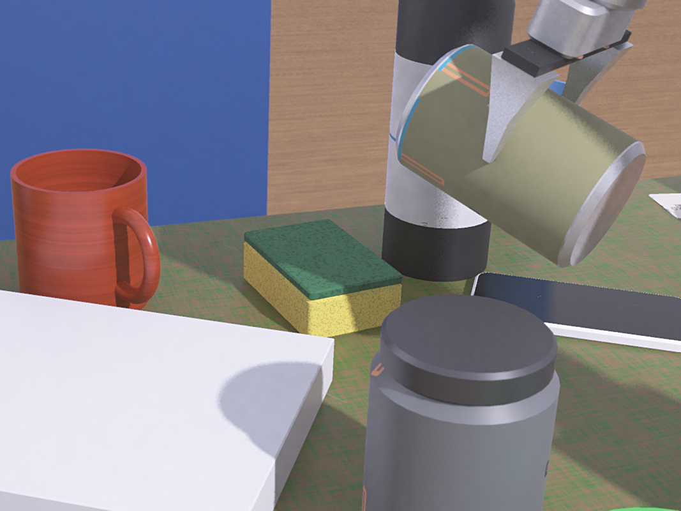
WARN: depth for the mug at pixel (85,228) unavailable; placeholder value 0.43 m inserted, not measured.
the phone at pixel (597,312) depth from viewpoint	0.712 m.
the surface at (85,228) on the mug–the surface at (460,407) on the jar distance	0.308 m.
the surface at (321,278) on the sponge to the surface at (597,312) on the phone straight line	0.182 m.
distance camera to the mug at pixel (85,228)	0.654 m.
